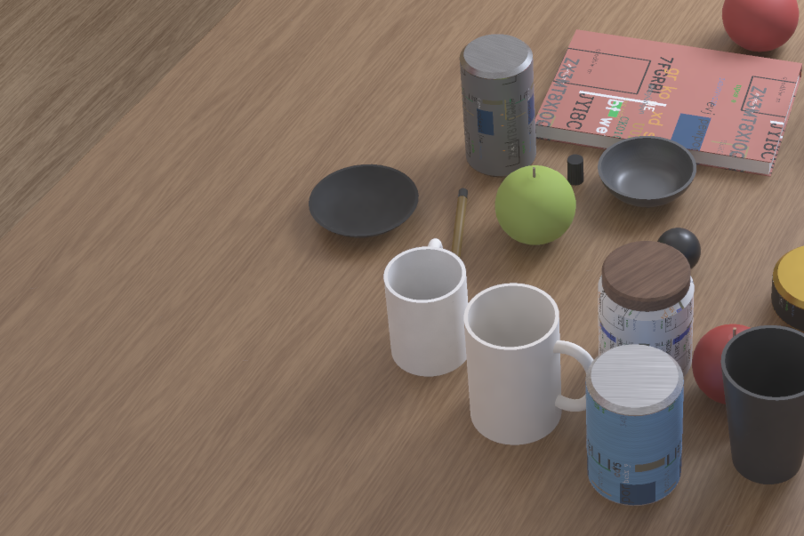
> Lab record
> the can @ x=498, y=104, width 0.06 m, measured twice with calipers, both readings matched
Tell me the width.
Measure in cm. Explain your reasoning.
Actual size ≈ 6.0 cm (your figure)
So the width is 6.0 cm.
